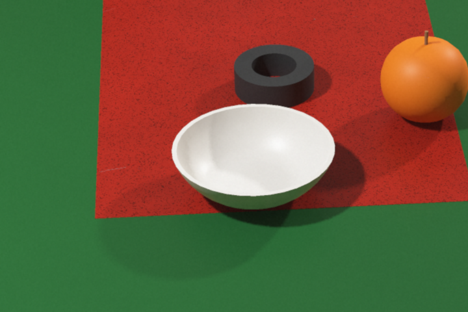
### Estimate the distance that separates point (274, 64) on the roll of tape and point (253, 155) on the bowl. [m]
about 0.11 meters

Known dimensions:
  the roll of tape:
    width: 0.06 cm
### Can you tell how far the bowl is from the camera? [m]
about 1.25 meters

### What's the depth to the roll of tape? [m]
about 1.33 meters

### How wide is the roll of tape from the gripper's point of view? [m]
It looks closer to 0.06 meters, so I'd double-check that 0.06 cm.

